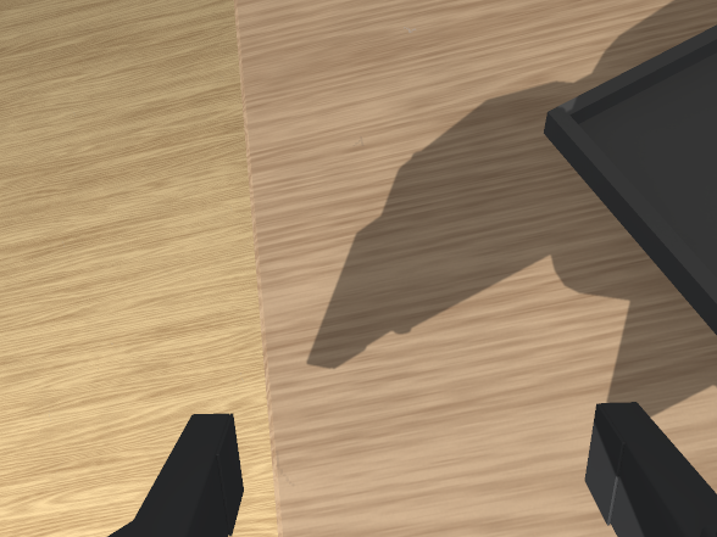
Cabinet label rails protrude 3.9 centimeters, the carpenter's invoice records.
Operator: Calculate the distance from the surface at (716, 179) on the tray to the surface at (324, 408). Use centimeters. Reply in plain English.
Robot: About 14 centimeters.
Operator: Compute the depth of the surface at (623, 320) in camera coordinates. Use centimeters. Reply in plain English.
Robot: 16.8 centimeters.
